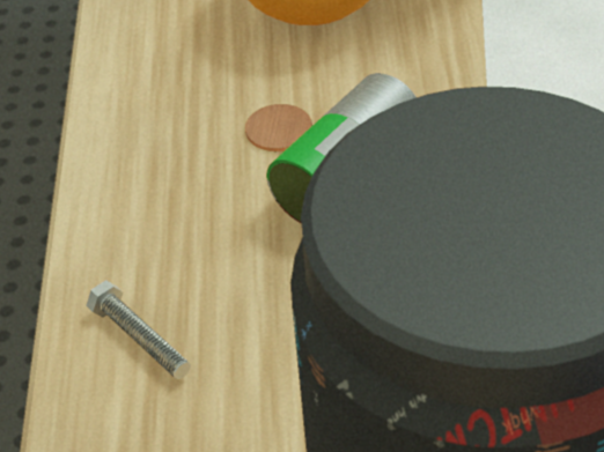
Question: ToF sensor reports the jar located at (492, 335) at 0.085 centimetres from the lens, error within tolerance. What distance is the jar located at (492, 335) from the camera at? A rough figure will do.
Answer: It looks closer to 23 centimetres, so I'd double-check that 0.085 centimetres.

